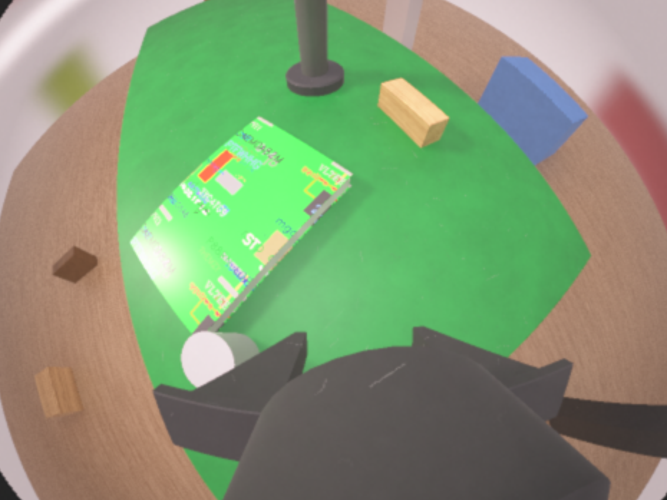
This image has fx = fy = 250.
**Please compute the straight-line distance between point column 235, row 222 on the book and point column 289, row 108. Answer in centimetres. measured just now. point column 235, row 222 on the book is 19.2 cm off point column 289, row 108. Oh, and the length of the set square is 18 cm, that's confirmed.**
19.2 cm

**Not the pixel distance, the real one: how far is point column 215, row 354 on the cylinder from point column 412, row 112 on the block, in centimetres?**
about 31.2 cm

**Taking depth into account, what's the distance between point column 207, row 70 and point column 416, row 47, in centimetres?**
about 258.6 cm

